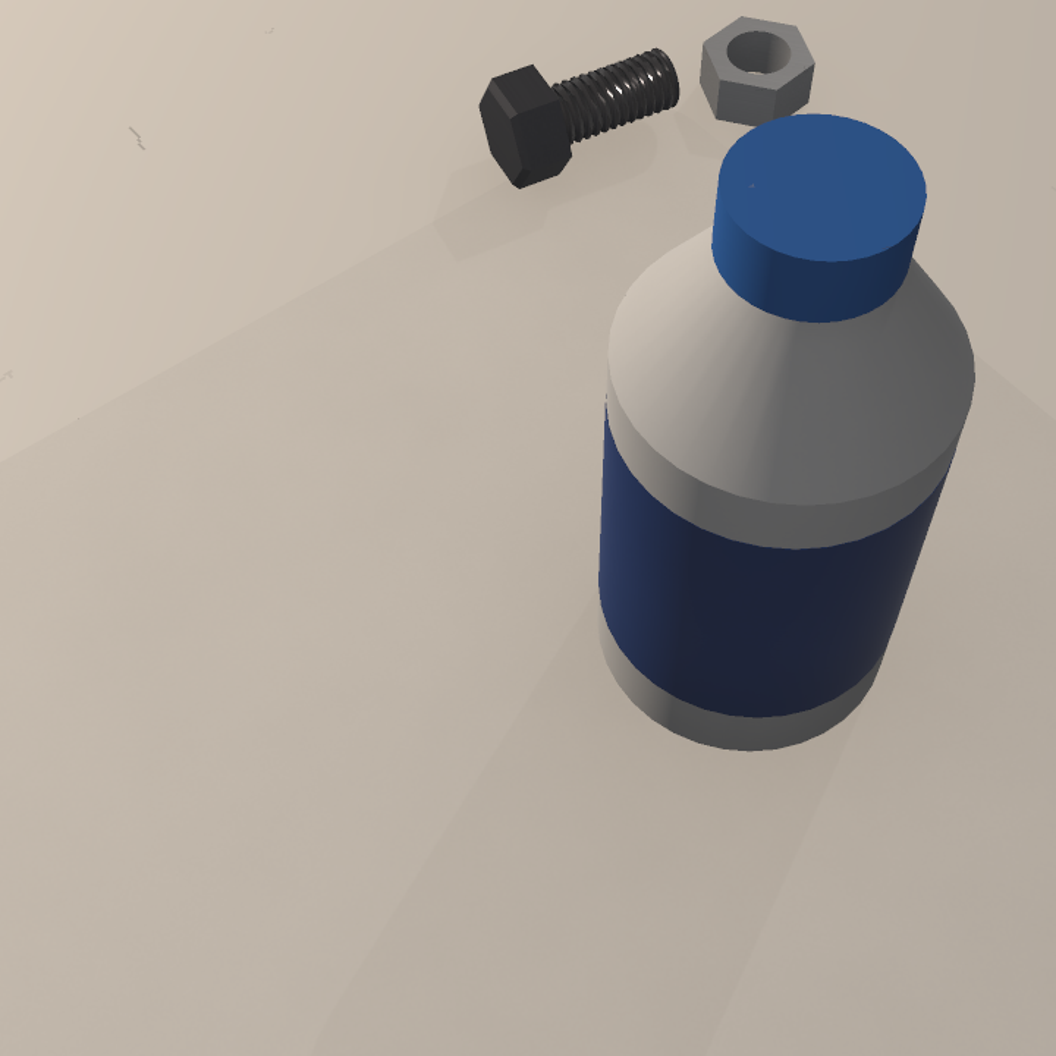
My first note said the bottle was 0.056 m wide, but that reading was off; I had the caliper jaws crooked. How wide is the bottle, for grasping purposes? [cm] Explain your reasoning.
Depth ≈ 26.0 cm
Edges: (607, 375), (941, 486)
Apparent size = sqrt((941 - 607)^2 + (486 - 375)^2) = 352 px
Focal length ≈ 1600 px
Actual size = depth * apparent size / focal length = 26.0 * 352 / 1600 = 5.7 cm
